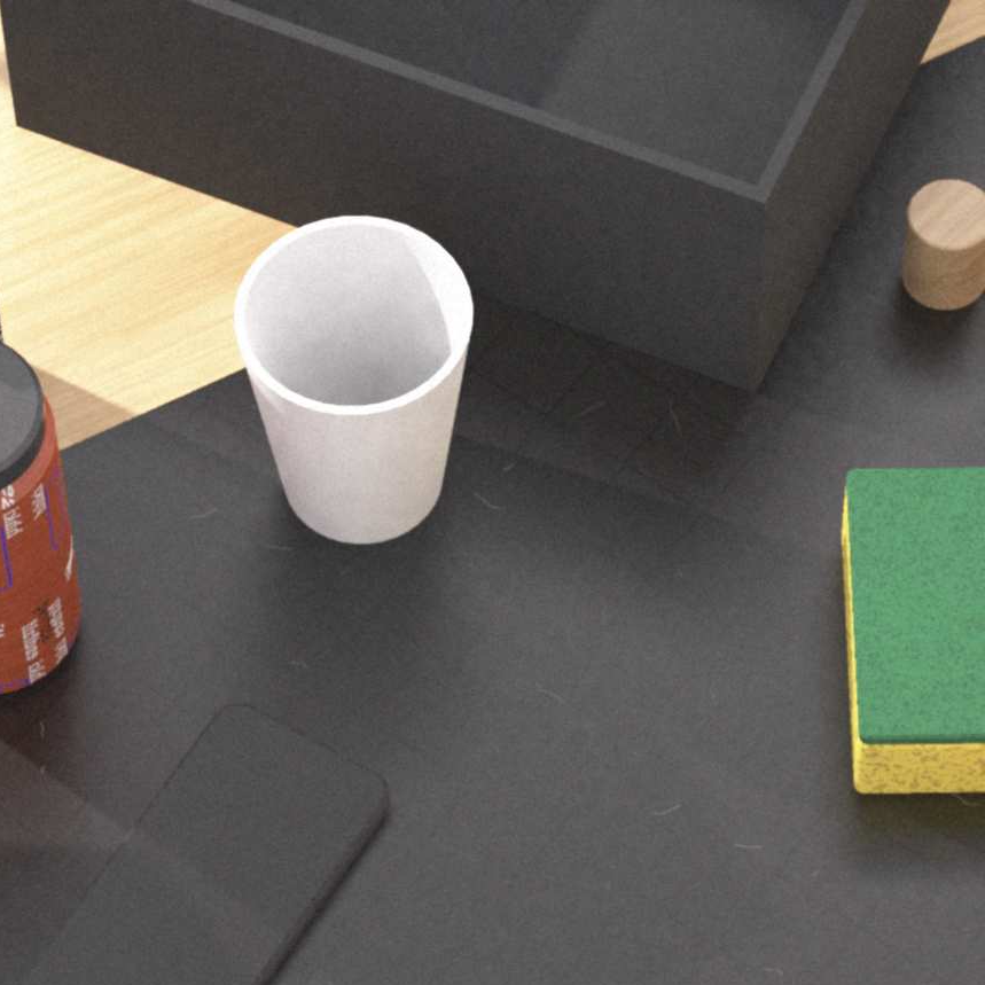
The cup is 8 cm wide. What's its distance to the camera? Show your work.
True span ≈ 8.0 cm (from the question)
Endpoints: (259, 409), (467, 344)
Apparent span = sqrt((467 - 259)^2 + (409 - 344)^2) = 218 px
Focal length ≈ 5640 px
Distance = focal length * true span / apparent span = 5640 * 8.0 / 218 = 207.0 cm
